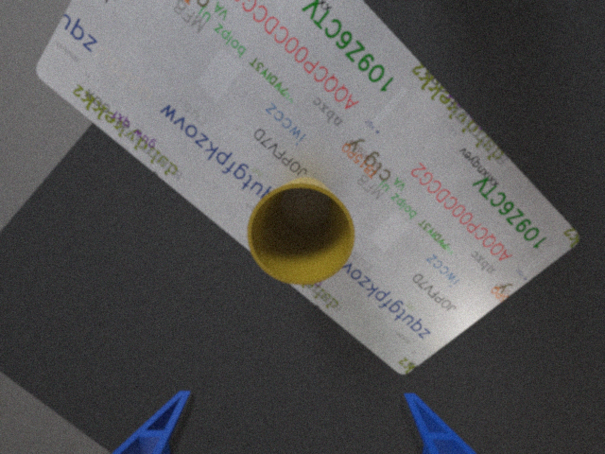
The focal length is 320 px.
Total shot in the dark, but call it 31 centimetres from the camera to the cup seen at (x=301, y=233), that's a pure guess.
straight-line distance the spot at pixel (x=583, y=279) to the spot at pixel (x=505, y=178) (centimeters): 14
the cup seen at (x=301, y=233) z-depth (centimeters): 32
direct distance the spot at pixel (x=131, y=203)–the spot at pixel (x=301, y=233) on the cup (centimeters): 18
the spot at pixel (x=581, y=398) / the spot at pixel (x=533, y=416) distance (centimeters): 6
